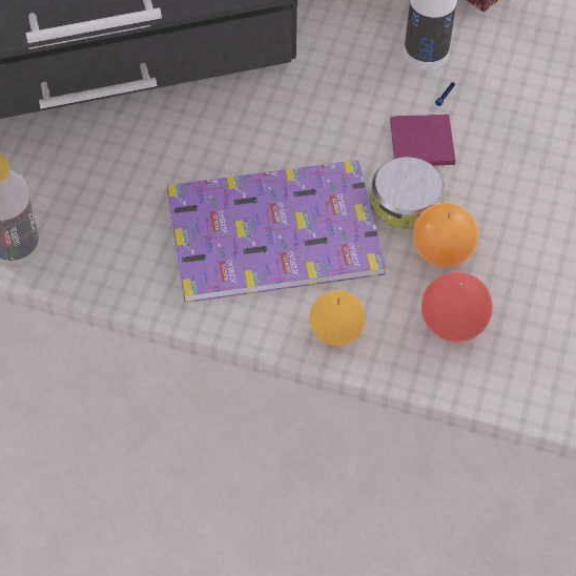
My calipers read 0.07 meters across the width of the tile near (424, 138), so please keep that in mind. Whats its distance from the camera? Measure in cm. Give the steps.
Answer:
Actual size ≈ 7.0 cm, as given
Edge pixels: (392, 141), (452, 139)
Size in pixels = √((452 - 392)² + (141 - 139)²) = 60 px
Focal length ≈ 1440 px
Depth = focal length · actual size / size in pixels = 1440 · 7.0 / 60 = 168.0 cm
